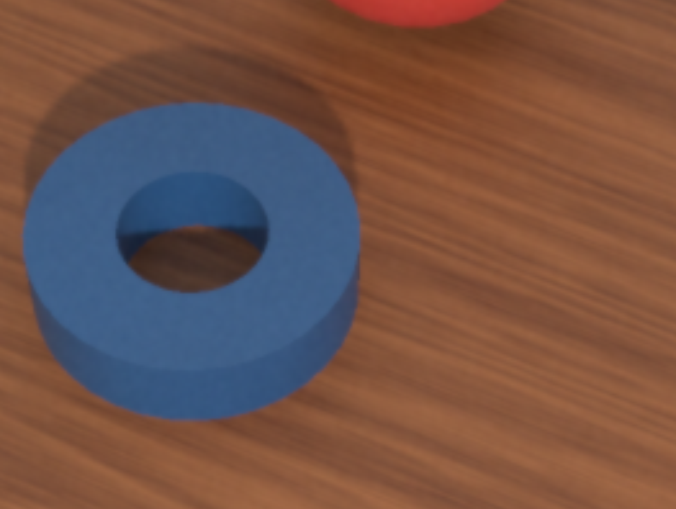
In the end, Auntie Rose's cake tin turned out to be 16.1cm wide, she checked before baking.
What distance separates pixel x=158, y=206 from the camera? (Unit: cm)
about 48.5cm
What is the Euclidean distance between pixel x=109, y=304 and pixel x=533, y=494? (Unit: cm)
about 9.6cm
